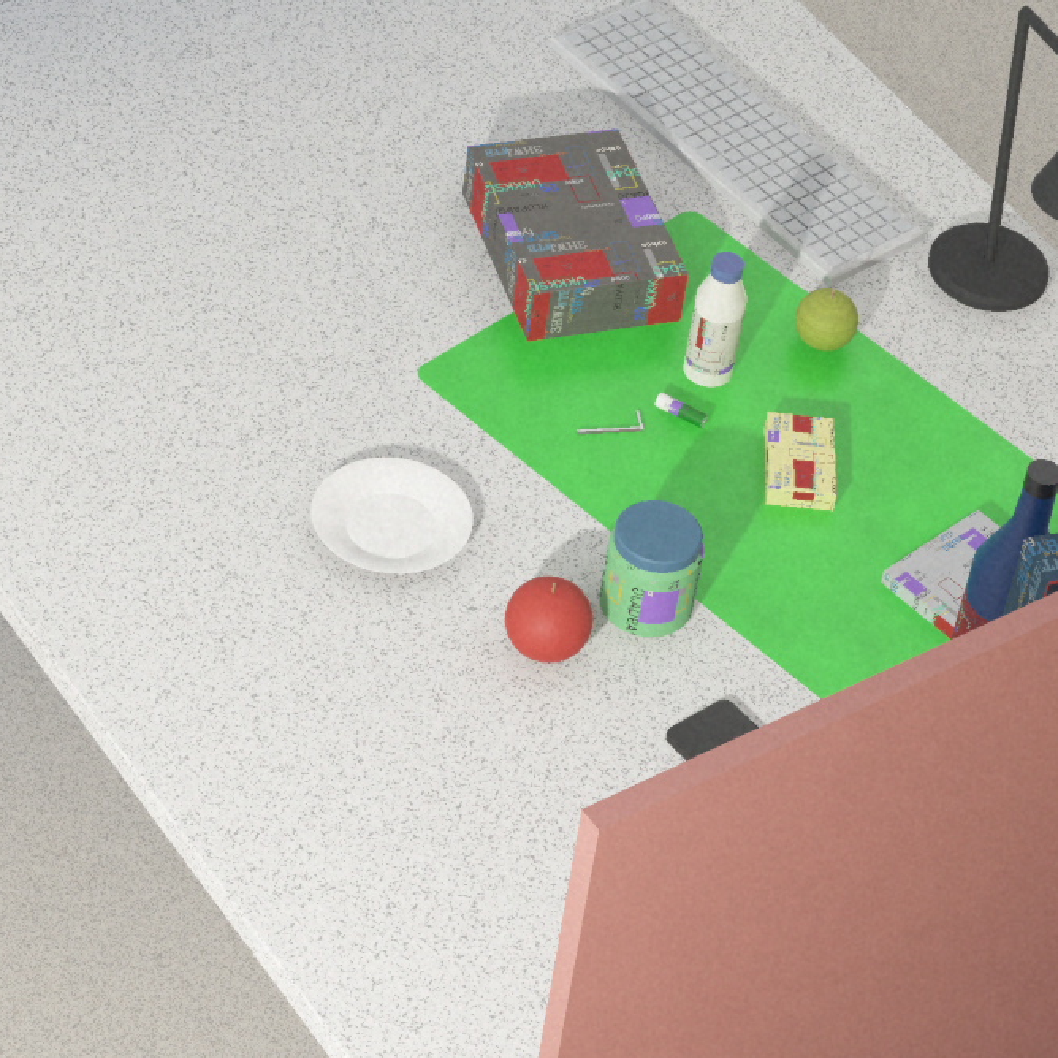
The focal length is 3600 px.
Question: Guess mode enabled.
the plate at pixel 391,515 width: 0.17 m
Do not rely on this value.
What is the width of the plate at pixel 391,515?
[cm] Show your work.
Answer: Depth: about 322.3 cm
Edges: (311, 515), (471, 515)
Apparent span = 471 - 311 = 160 px
True span = depth * apparent span / focal length = 322.3 * 160 / 3600 = 14.3 cm
